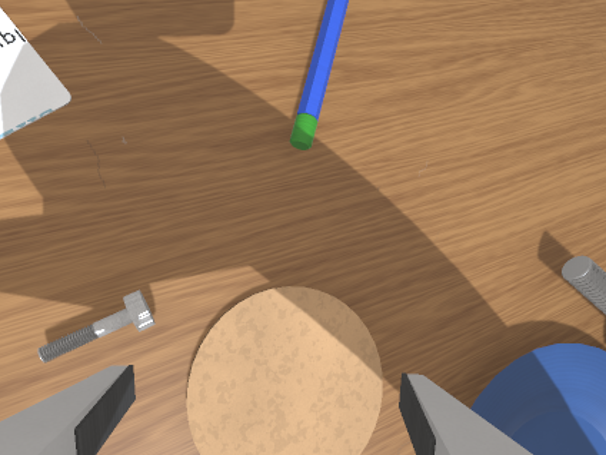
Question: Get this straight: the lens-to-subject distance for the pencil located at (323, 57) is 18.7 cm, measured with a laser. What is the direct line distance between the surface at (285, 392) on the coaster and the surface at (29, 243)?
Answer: It comes to 11.4 cm.

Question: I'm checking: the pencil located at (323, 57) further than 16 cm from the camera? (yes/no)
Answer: Yes

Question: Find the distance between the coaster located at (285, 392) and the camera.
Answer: 16.2 cm.

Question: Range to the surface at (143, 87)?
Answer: The depth is 16.9 cm.

